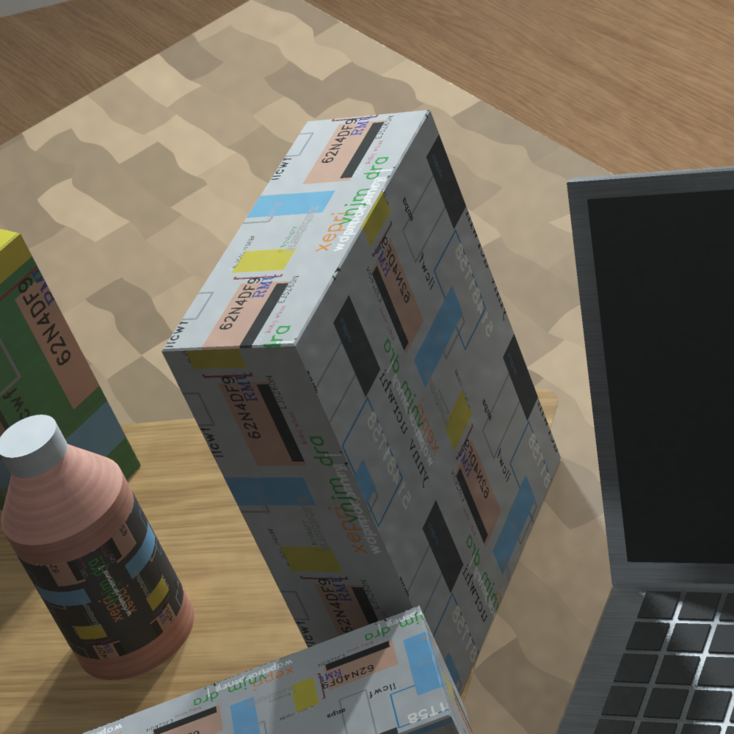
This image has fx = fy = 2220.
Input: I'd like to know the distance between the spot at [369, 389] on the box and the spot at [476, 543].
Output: 12.3cm
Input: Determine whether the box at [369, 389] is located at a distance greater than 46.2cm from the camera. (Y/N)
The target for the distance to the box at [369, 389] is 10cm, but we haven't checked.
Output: Y
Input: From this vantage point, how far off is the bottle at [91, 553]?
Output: 104.3cm
